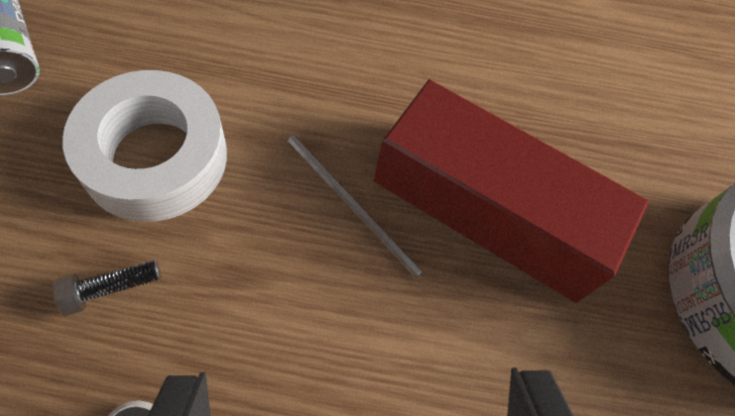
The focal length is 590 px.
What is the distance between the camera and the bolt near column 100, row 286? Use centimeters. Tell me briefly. Close to 20 cm.
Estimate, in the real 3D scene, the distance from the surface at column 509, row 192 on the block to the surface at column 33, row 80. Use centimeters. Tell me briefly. They're about 19.4 cm apart.
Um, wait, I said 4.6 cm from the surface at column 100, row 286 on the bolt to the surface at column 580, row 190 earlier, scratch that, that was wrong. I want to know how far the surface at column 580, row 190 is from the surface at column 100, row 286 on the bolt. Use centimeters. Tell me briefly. approx 16.7 cm
